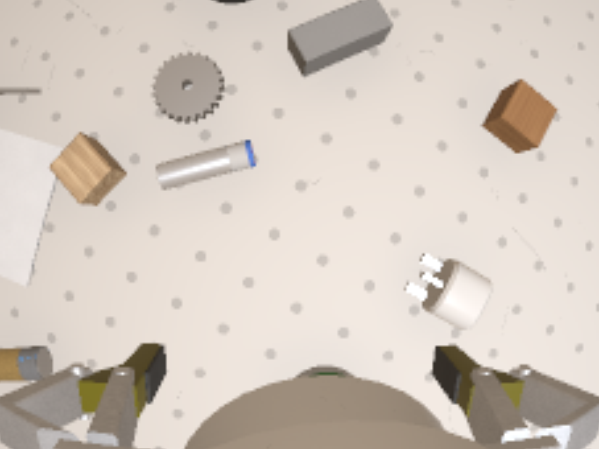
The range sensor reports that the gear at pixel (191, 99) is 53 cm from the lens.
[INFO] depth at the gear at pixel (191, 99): 53 cm
